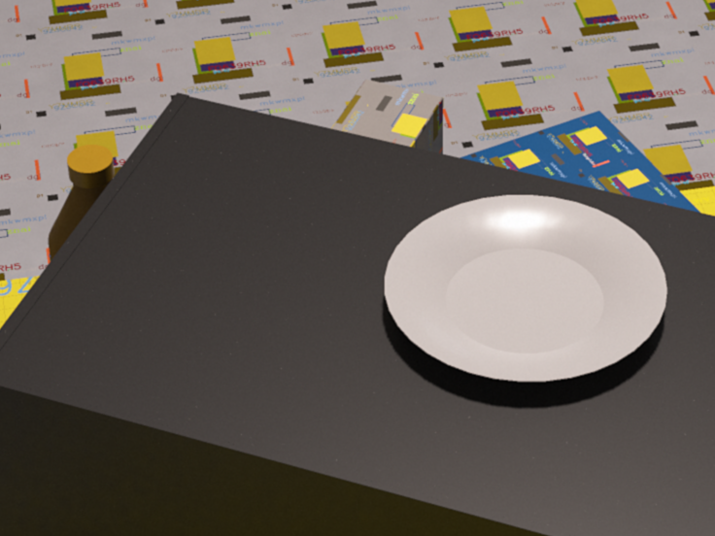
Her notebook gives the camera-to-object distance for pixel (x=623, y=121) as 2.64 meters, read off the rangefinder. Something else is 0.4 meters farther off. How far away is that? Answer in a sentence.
Going by the figure you gave, it's 3.04 meters.
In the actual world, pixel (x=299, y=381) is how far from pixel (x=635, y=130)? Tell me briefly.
1.54 meters
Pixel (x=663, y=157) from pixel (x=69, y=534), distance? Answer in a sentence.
It comes to 1.49 meters.
